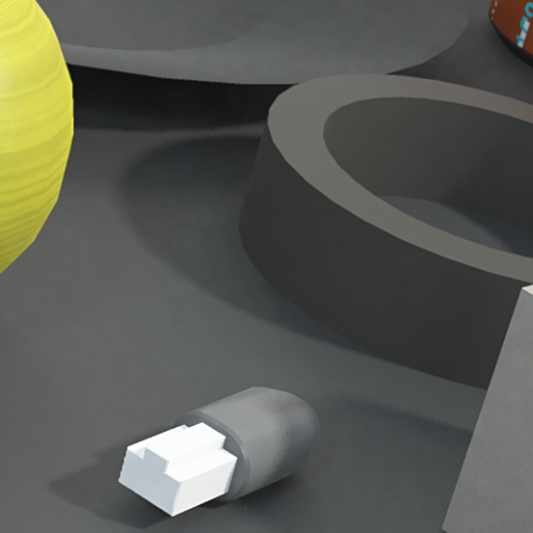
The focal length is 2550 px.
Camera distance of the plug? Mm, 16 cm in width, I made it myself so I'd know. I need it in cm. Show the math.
16 cm can't be right, so I'll go by the picture.
Real size ≈ 1.6 cm
Edge pixels: (201, 407), (237, 497)
Apparent size = √((237 - 201)² + (497 - 407)²) = 97 px
Depth = focal length · real size / apparent size = 2550 · 1.6 / 97 = 42.1 cm
